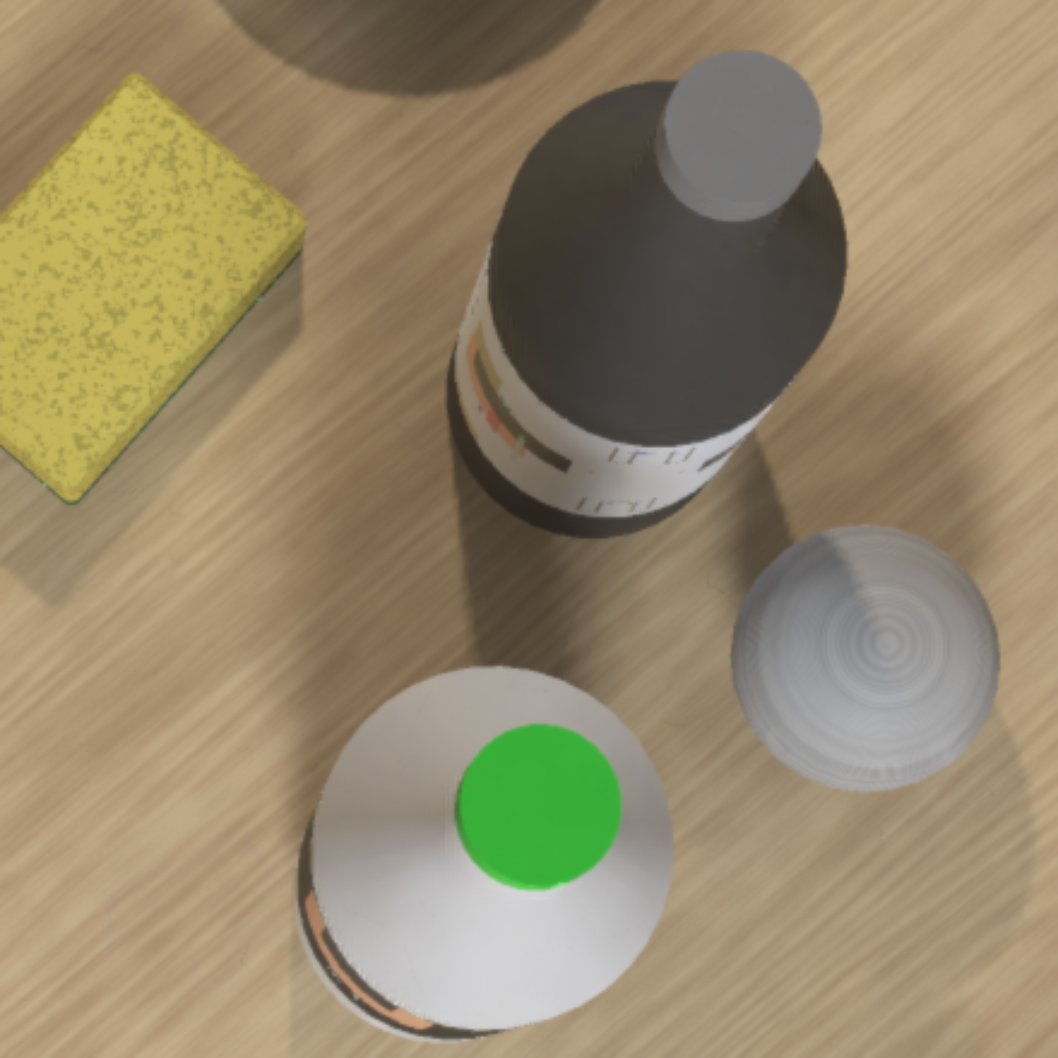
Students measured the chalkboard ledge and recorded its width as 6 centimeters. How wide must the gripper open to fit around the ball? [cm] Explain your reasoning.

Distance from the camera ≈ 103.7 cm
Opposite edges: (738, 700), (991, 616)
Size in pixels = √((991 − 738)² + (700 − 616)²) = 267 px
Focal length ≈ 4190 px
True size = distance from the camera × size in pixels / focal length = 103.7 × 267 / 4190 = 6.6 cm
